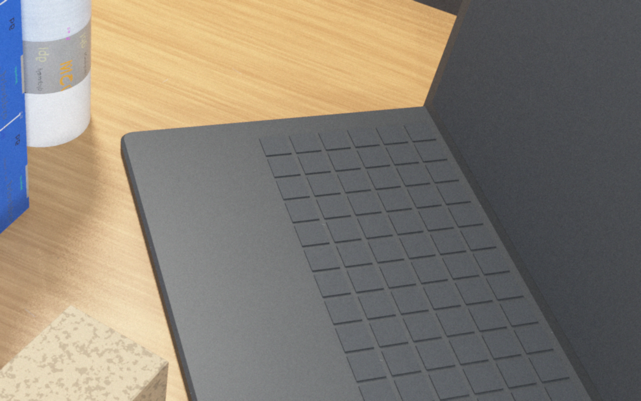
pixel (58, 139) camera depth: 68.7 centimeters.
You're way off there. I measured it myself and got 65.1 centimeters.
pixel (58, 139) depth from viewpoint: 65.1 centimeters.
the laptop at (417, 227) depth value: 62.8 centimeters.
